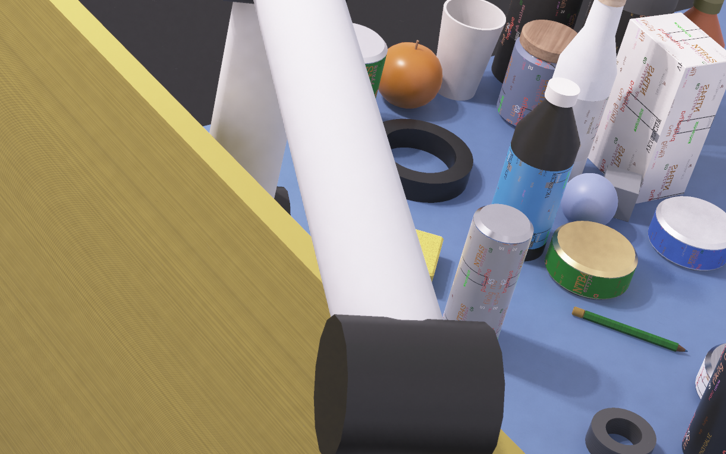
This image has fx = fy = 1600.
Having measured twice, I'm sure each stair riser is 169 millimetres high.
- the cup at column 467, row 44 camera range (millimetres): 1705
